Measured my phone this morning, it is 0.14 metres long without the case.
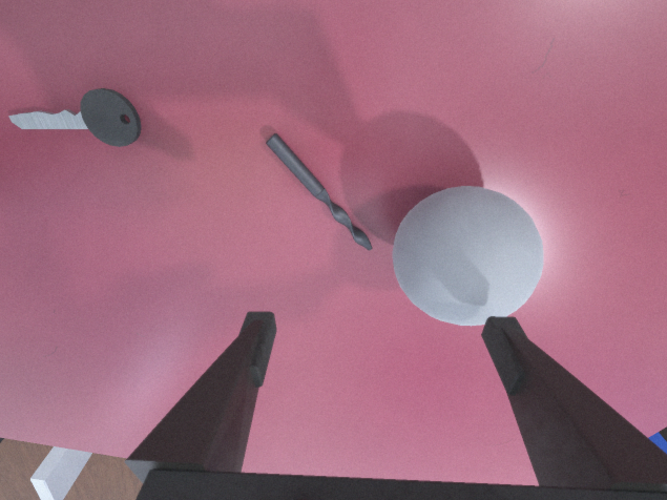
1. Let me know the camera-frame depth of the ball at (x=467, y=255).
0.102 metres
